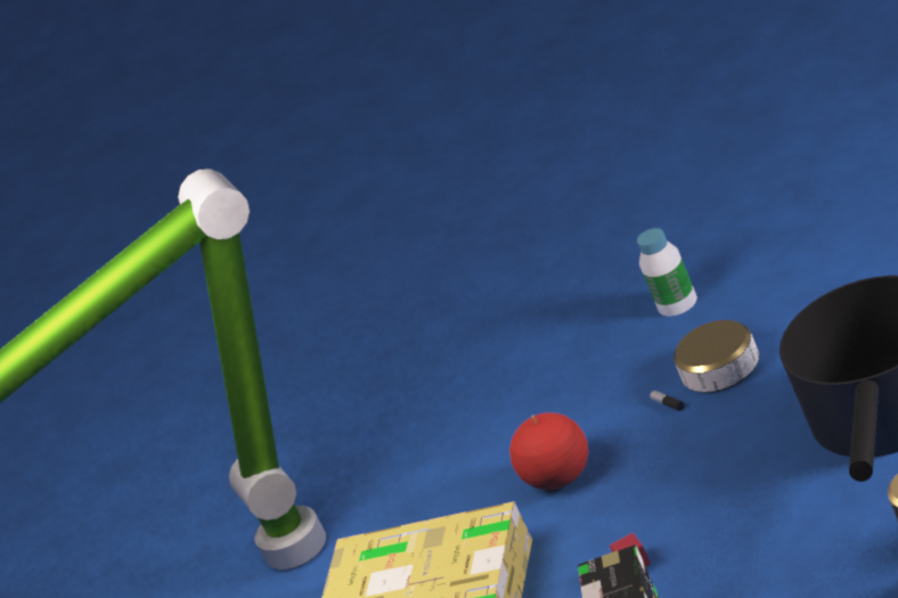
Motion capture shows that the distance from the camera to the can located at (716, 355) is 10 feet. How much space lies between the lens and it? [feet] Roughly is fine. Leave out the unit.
10
